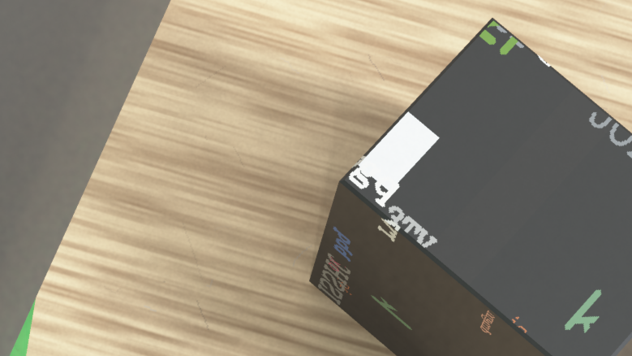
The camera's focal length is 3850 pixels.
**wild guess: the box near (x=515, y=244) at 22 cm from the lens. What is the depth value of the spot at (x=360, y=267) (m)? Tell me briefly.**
About 0.855 m.

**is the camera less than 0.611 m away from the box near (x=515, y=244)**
No.

